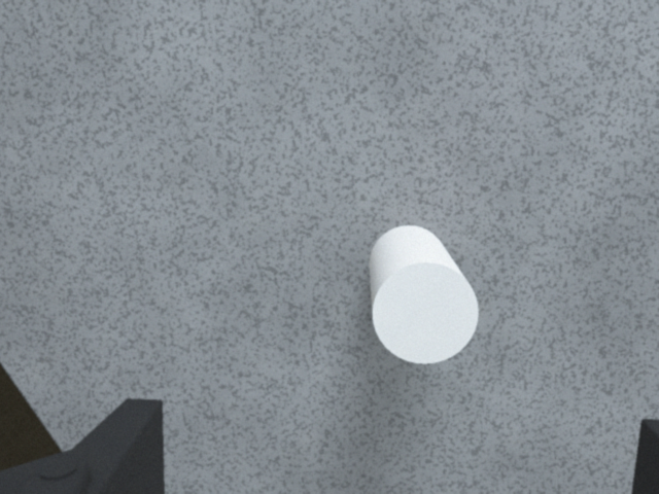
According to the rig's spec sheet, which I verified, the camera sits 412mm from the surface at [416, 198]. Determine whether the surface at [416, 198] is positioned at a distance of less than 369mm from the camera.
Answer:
No
